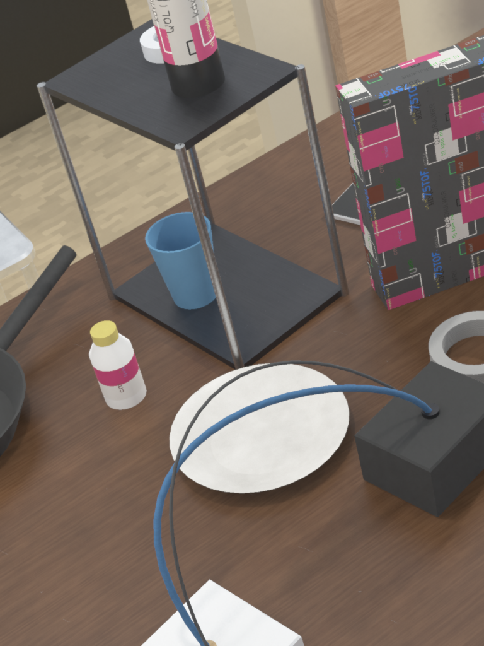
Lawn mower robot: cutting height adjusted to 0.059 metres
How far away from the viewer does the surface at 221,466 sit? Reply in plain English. It's about 1.48 metres away.
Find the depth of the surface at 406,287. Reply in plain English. It's roughly 1.61 metres from the lens.
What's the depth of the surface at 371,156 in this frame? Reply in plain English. I'd estimate 1.49 metres.
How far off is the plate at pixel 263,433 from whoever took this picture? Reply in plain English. It's about 1.5 metres away.
